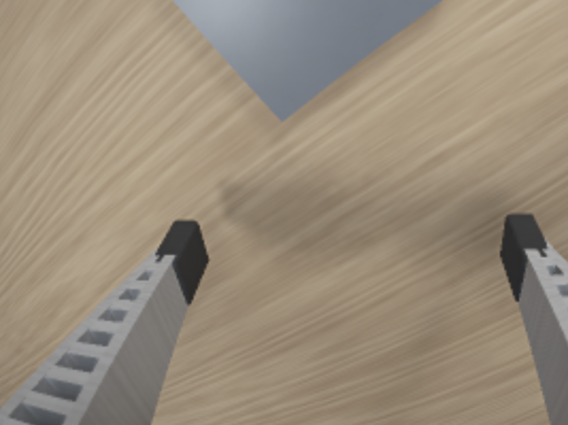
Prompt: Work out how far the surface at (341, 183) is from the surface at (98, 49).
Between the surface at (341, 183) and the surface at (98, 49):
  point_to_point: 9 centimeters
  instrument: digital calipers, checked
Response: 9 centimeters

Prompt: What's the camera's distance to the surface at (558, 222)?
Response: 14.2 centimeters

